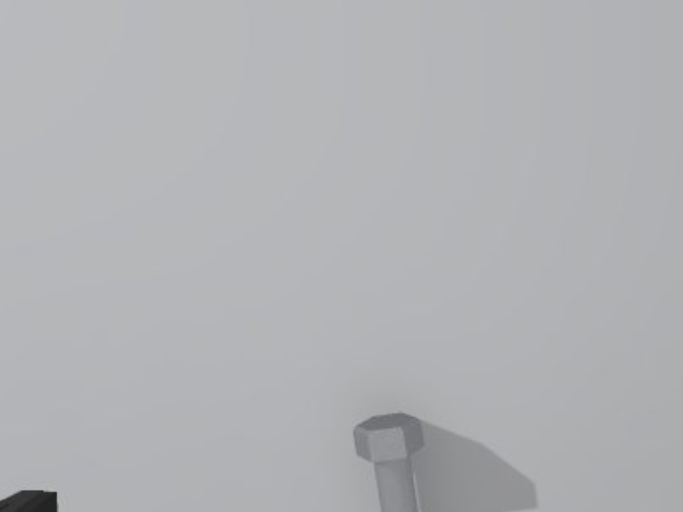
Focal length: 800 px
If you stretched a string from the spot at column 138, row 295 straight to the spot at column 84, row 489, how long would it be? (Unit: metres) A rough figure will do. about 0.03 m
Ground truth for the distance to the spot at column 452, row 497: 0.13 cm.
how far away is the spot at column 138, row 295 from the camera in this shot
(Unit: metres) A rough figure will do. about 0.13 m
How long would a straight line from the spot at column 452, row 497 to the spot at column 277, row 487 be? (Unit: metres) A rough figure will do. about 0.03 m
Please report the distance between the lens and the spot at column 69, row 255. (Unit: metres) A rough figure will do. about 0.13 m
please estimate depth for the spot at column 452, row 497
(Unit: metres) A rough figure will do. I think there's been a mix-up: it looks like 0.13 m, not 0.13 cm.
